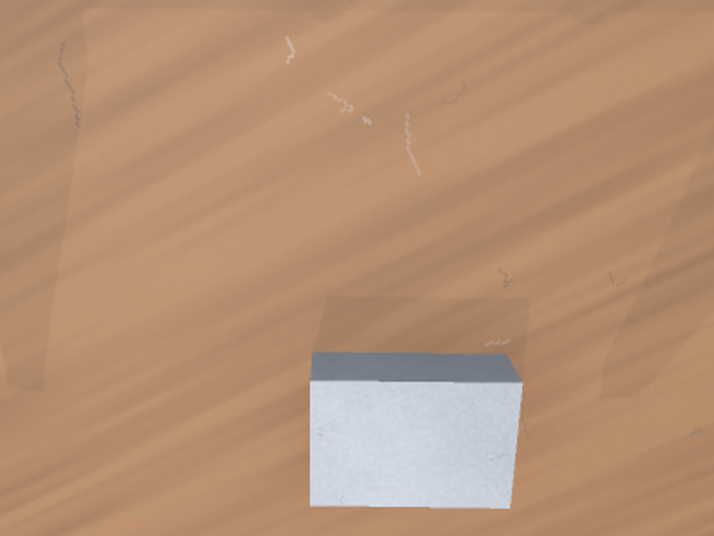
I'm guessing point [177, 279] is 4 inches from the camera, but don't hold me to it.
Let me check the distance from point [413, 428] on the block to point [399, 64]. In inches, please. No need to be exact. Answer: ~2 inches
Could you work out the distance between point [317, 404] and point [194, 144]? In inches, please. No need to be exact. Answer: ~2 inches
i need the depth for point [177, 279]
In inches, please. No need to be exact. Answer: ~5 inches
